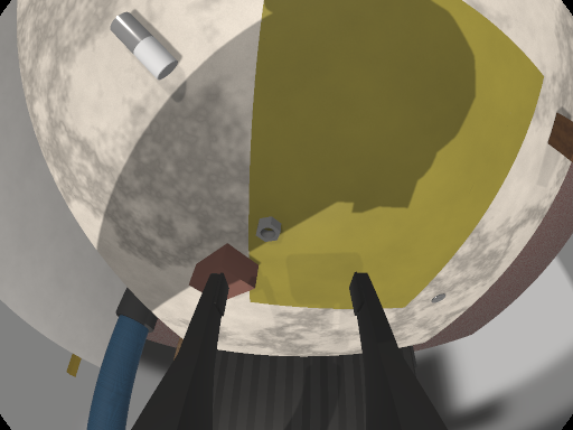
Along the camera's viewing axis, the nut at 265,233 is 15.9 cm out.
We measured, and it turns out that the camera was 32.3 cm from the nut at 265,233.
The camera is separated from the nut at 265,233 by 32.3 cm.
